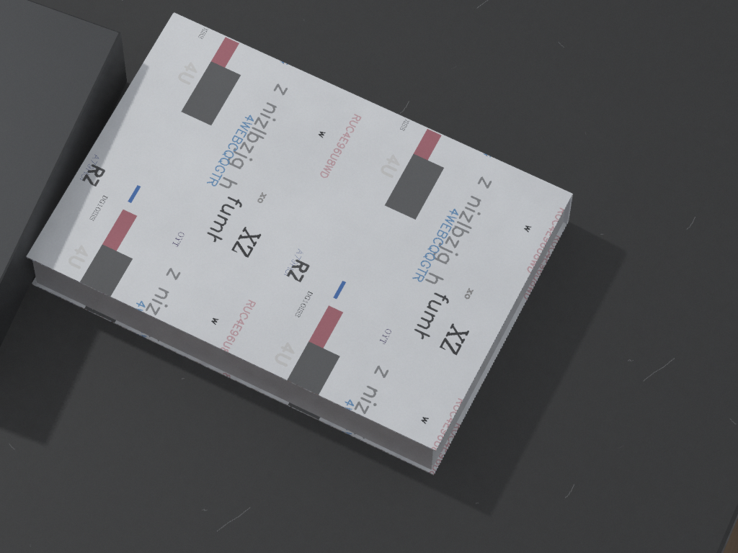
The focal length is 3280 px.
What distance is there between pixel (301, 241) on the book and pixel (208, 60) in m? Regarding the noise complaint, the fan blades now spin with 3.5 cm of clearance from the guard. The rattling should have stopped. approx 0.11 metres
